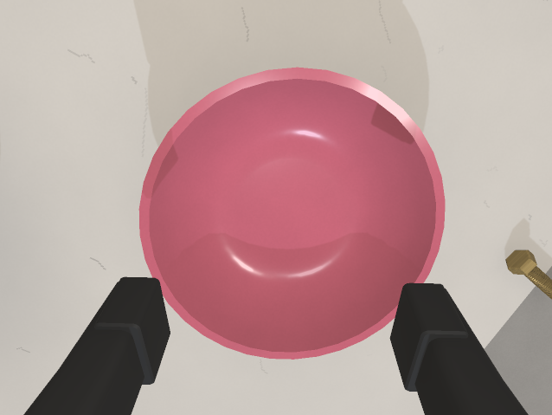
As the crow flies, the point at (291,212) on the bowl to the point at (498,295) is 0.099m.
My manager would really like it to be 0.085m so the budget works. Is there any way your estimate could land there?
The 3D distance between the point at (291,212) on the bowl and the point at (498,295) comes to 0.099m.
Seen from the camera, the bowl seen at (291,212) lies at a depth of 0.137m.
